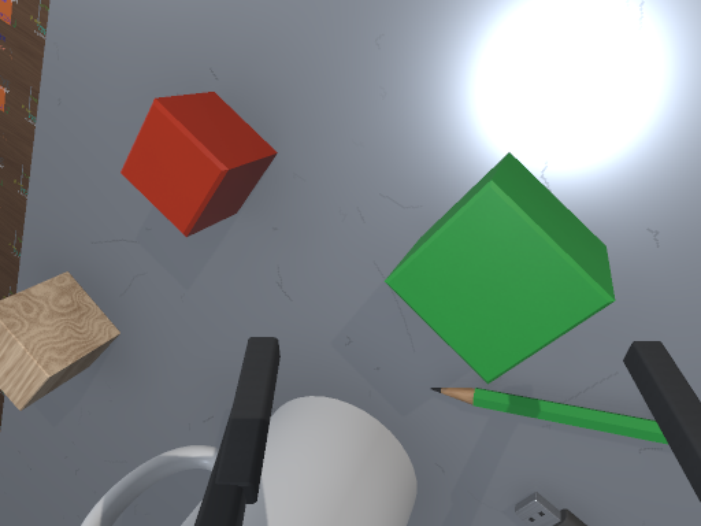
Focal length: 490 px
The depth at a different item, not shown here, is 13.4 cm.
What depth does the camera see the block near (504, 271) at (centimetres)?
around 12.2 cm
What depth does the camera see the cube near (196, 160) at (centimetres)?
around 15.6 cm
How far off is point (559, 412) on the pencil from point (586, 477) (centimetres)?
around 3.4 cm
